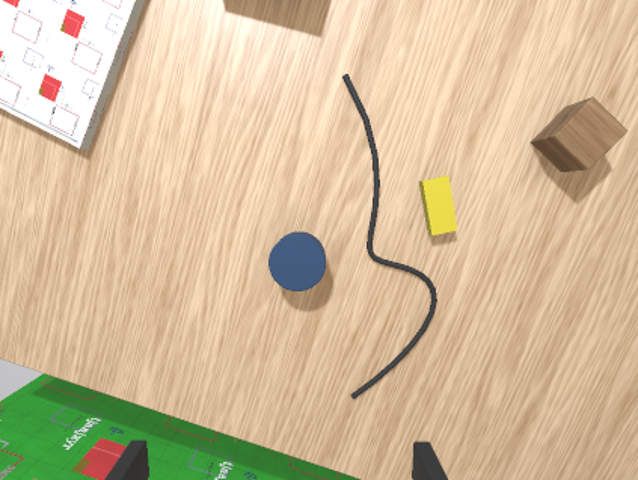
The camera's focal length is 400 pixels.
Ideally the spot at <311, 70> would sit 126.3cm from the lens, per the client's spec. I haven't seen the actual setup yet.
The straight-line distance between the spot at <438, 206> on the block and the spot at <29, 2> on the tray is 45.2cm.
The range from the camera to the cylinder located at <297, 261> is 38.7cm.
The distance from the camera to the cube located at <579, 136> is 36.9cm.
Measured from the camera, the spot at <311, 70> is 40.6cm away.
